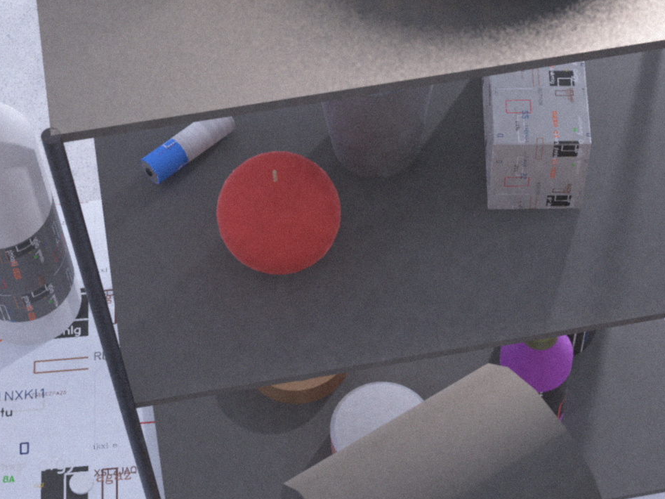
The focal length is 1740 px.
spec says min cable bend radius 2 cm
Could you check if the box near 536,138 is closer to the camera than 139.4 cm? yep
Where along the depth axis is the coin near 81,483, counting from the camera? 144.1 cm
